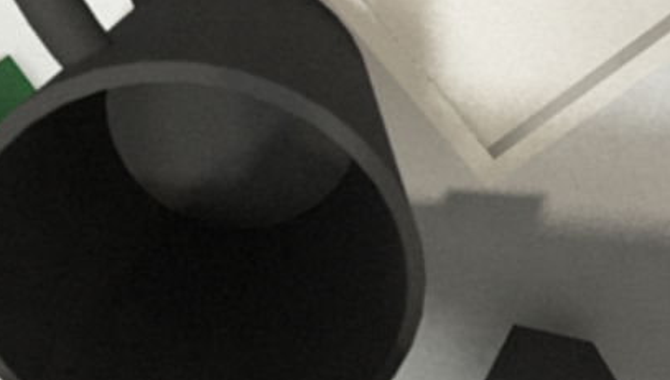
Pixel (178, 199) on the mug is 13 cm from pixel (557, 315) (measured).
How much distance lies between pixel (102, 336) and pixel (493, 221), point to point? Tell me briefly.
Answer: Straight line: 12.3 cm.
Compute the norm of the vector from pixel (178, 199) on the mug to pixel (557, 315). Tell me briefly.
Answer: According to the information above, 13 cm.
